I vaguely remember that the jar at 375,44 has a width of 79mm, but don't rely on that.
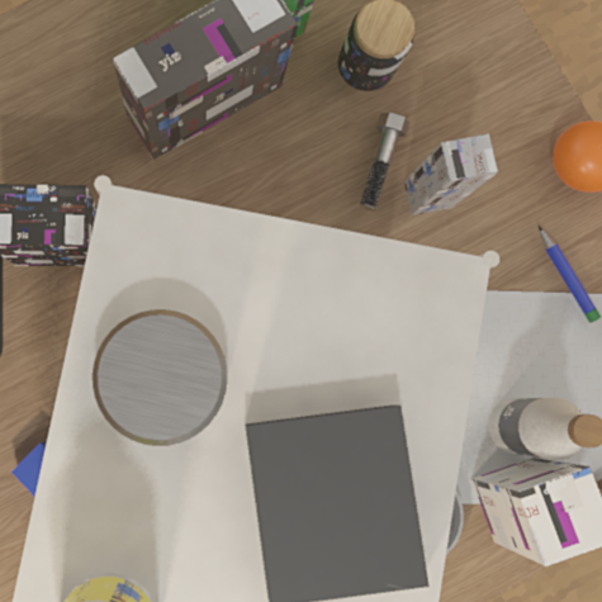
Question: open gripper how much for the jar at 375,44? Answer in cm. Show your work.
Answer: Depth: about 114.3 cm
Endpoints: (349, 31), (402, 58)
Span in the image = sqrt((402 - 349)^2 + (58 - 31)^2) = 59 px
Focal length: about 1080 px
Actual span = depth * span in the image / focal length = 114.3 * 59 / 1080 = 6.2 cm
